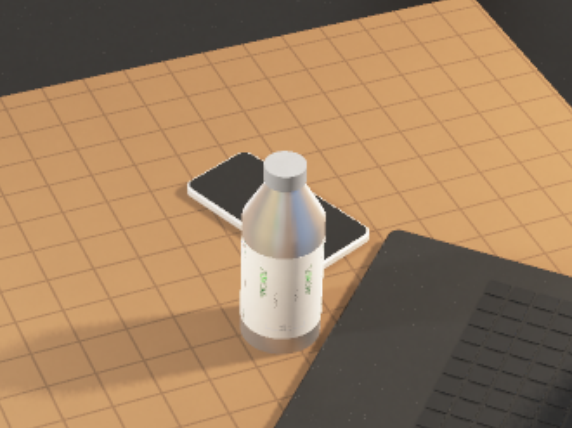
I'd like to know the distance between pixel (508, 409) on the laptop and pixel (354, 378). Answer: Approximately 11 cm.
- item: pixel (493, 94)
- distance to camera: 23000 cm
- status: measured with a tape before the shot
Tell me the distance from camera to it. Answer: 23000 cm can't be right. It looks like about 181 cm.
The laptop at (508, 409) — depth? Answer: That's 149 cm.
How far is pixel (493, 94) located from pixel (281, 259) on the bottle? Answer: The distance is about 39 cm.
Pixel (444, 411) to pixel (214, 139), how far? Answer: Just about 37 cm.
